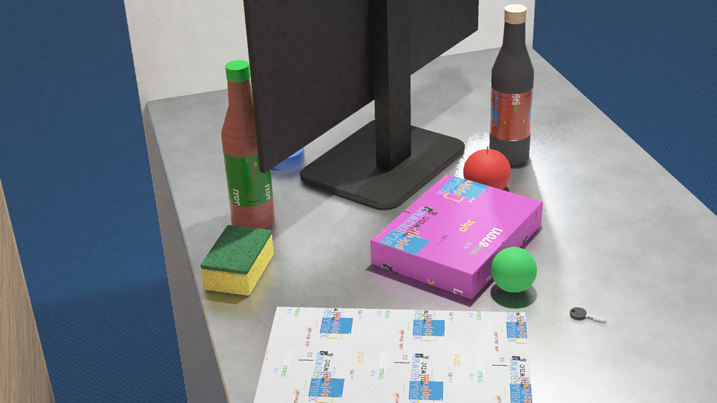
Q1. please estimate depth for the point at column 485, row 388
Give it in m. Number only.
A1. 1.144

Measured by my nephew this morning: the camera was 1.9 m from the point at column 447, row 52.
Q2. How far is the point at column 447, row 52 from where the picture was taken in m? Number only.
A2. 1.9

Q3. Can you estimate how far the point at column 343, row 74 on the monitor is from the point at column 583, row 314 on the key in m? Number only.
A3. 0.447

